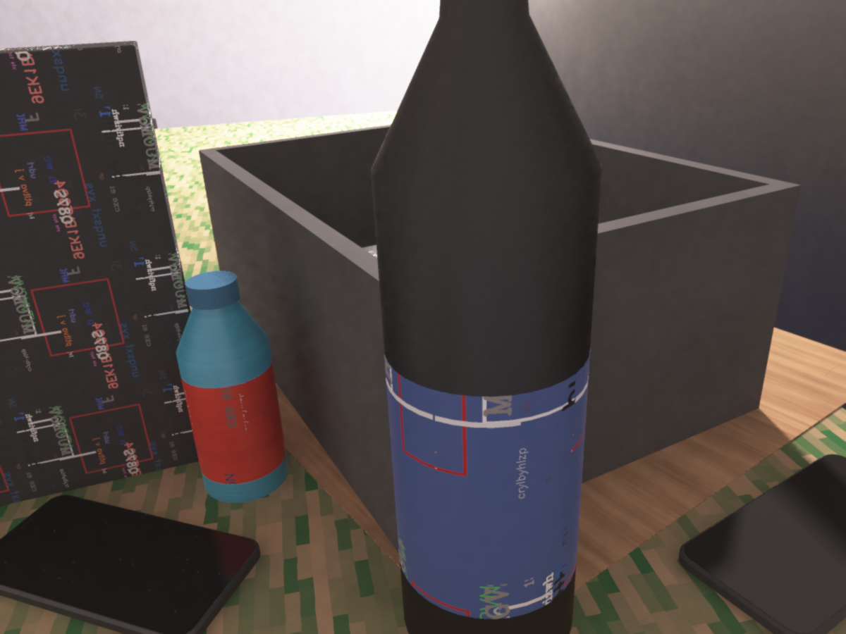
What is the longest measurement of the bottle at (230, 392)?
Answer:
I'd put the bottle at (230, 392) at 0.15 meters.
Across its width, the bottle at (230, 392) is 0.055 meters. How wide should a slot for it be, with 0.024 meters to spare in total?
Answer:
Going by the figure you gave, it's 0.079 meters.
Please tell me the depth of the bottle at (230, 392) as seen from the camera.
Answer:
That's 0.424 meters.
